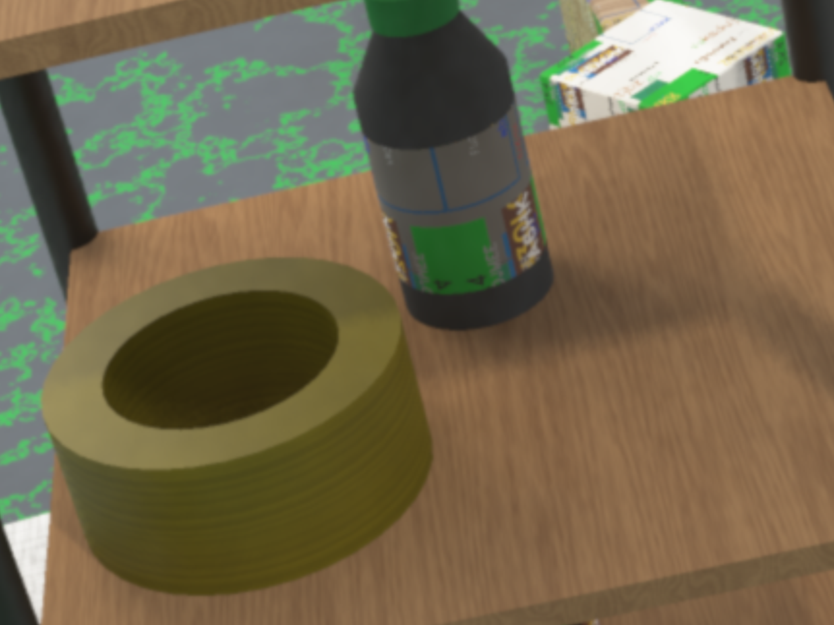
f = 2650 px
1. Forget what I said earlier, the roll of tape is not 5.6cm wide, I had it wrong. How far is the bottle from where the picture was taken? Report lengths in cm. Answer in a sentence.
Measured from the camera, the bottle is 85.9cm away.
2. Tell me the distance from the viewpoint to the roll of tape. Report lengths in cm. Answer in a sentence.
The depth of the roll of tape is 77.7cm.
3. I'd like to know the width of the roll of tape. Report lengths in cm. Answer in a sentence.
The roll of tape measures 11.1cm across.
